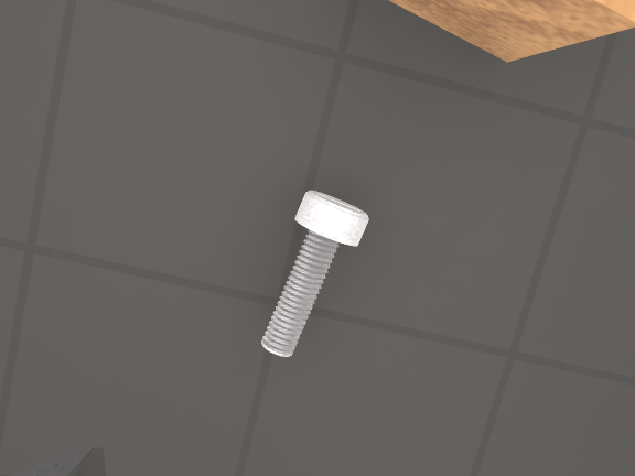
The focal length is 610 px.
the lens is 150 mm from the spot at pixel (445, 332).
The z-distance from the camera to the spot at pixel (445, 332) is 150 mm.
